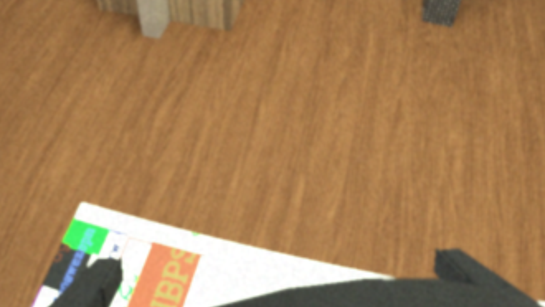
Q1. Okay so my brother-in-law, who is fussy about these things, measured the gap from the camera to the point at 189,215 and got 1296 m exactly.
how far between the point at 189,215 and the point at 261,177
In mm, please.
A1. 209 millimeters

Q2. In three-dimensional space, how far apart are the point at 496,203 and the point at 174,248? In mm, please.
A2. 1067 millimeters

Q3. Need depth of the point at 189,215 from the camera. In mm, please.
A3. Roughly 1296 millimeters. The 1296 m figure must have the wrong number or unit.

